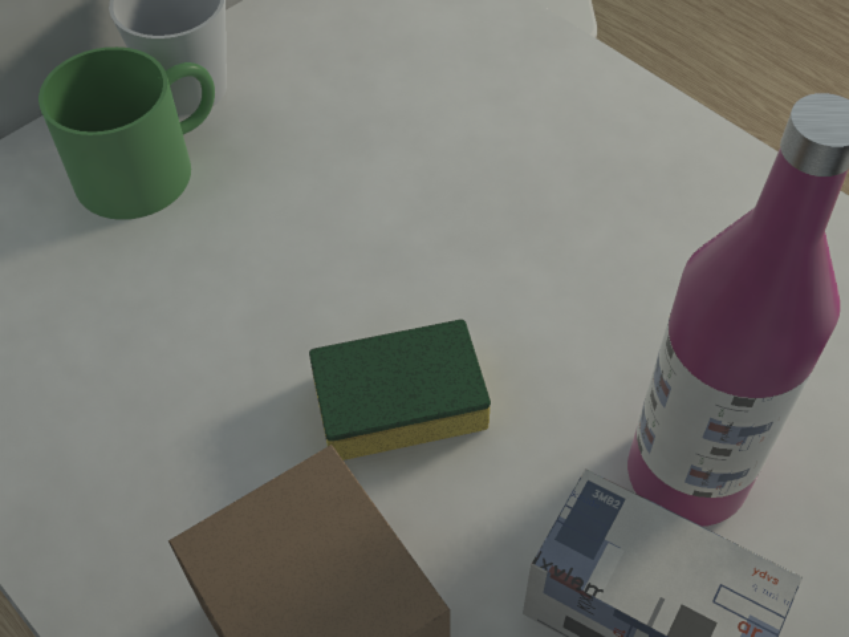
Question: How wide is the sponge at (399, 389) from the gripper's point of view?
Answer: 0.073 metres

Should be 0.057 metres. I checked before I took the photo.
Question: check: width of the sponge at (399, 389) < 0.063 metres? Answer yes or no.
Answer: yes

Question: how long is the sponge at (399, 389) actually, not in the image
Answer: 0.08 metres

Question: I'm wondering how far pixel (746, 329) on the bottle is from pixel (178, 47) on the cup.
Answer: 0.385 metres

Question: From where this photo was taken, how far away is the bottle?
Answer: 0.389 metres

